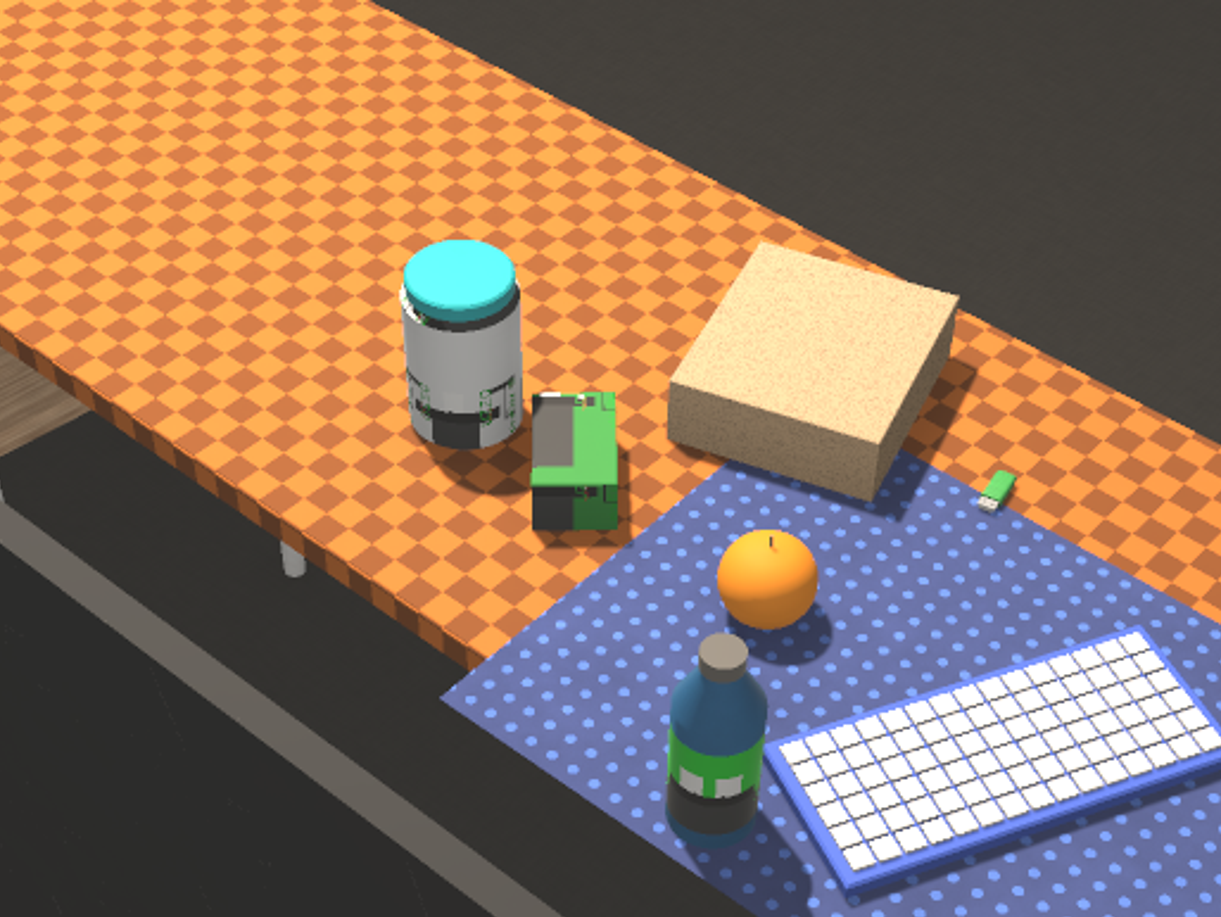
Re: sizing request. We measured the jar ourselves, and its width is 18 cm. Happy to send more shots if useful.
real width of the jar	18 cm
